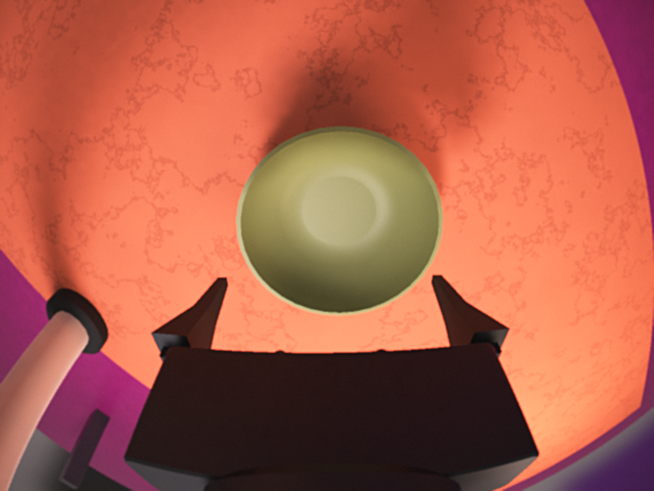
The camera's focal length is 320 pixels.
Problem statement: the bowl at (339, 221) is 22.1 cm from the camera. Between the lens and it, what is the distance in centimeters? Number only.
22.1

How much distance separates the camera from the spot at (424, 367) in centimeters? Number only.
8.5

